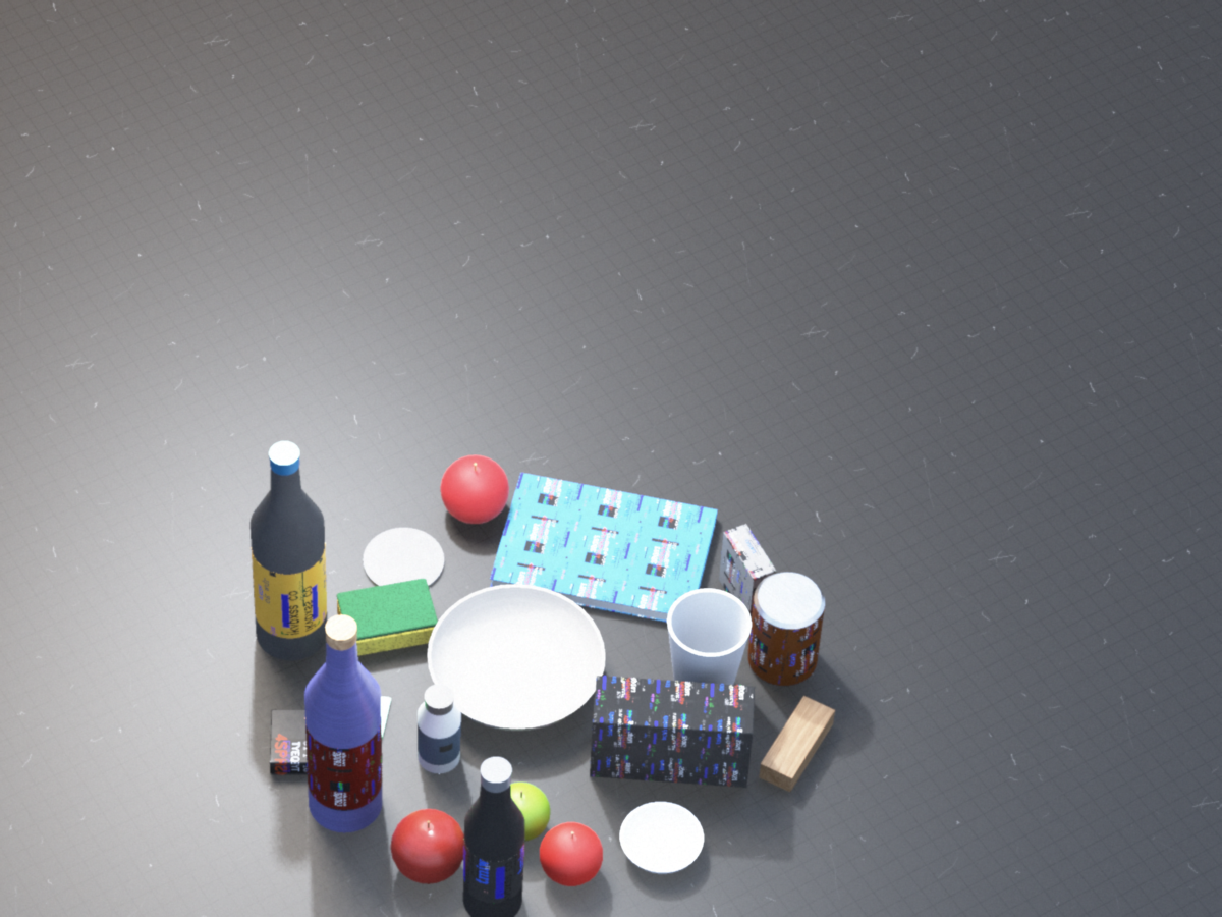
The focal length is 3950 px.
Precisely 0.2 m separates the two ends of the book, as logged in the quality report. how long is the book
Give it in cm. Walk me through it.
True span ~ 20.0 cm, as given
Answer: 20.0 cm
